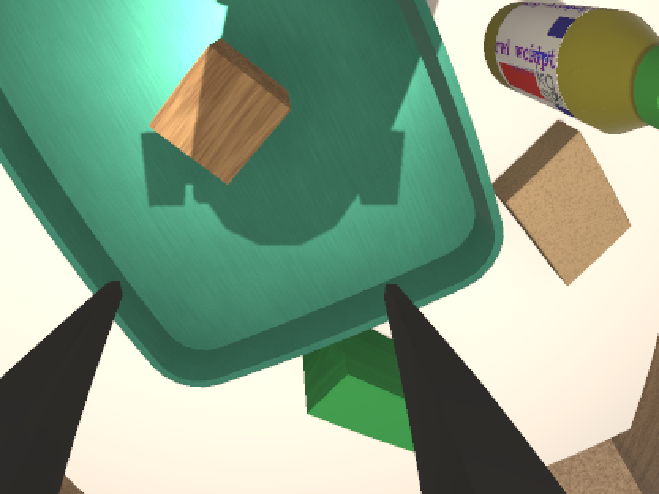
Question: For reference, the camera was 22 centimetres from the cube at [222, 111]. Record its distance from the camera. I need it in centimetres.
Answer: 22 cm.

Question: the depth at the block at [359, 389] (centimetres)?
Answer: 30.2 cm.

